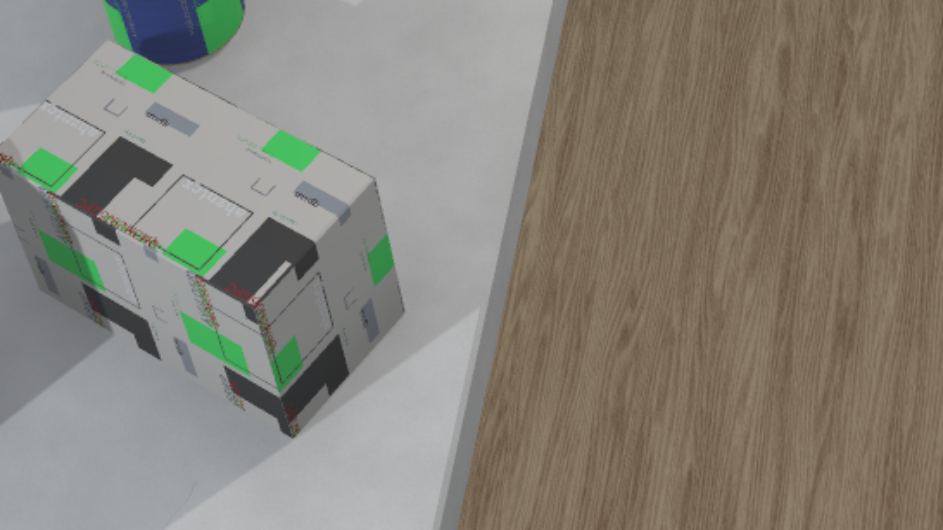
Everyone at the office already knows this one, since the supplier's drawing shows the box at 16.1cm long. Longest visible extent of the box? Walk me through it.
Actual size ≈ 16.1 cm (your figure)
There's nothing to calculate: the length is 16.1 cm.
